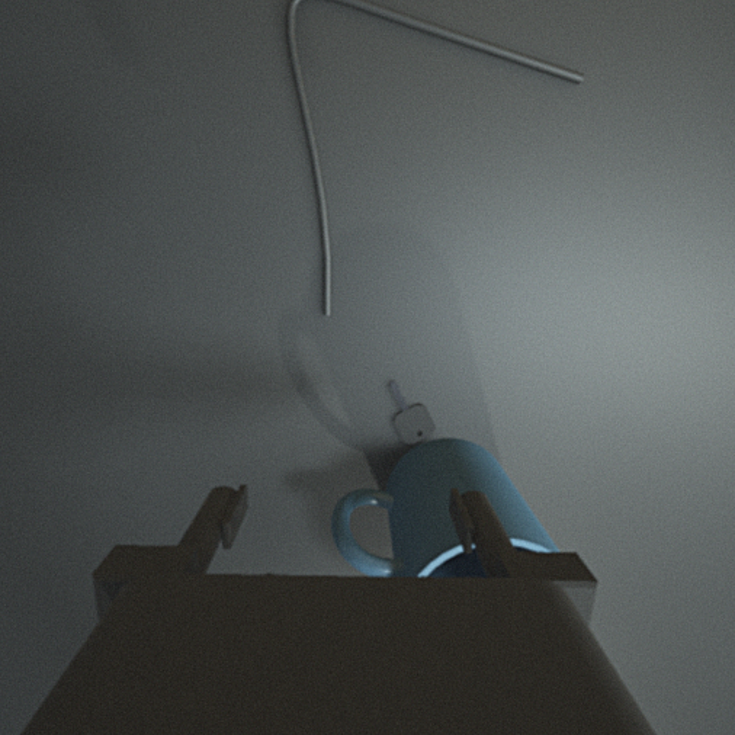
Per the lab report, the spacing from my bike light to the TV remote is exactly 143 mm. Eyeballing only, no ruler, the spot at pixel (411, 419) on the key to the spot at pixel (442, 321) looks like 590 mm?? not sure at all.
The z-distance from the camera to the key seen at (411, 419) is 300 mm.
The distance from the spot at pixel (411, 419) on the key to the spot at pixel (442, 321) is 66 mm.
